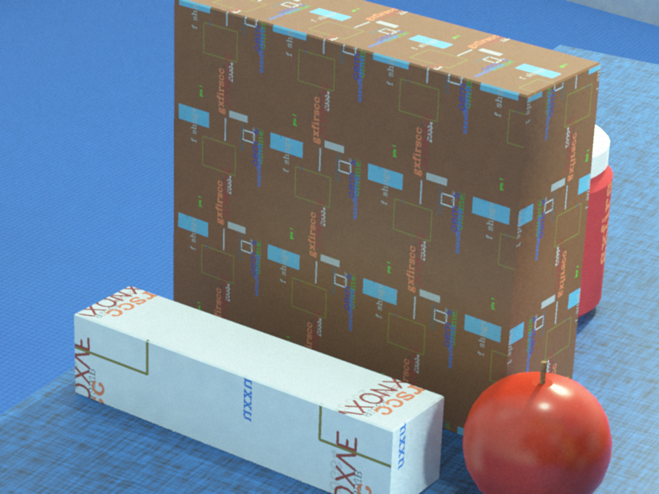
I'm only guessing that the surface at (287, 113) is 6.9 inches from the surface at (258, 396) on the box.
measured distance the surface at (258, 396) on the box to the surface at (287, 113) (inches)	5.5
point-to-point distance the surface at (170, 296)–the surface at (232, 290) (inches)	87
